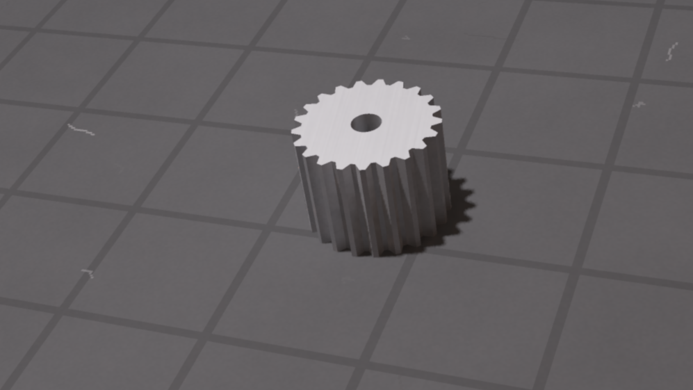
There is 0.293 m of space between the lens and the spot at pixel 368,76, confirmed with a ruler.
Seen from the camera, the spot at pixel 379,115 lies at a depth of 0.243 m.
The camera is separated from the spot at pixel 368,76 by 0.293 m.
